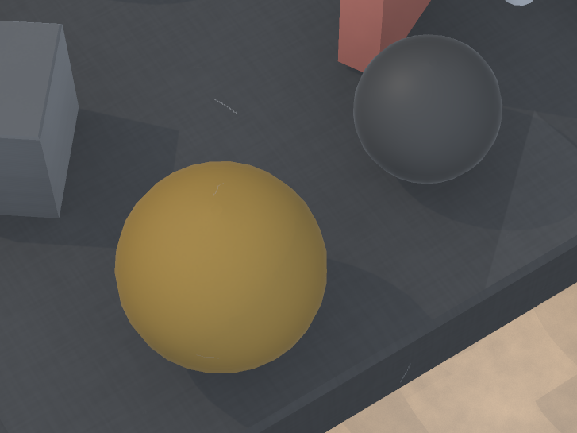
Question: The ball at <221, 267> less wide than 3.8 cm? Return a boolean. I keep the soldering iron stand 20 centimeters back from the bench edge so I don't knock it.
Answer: false

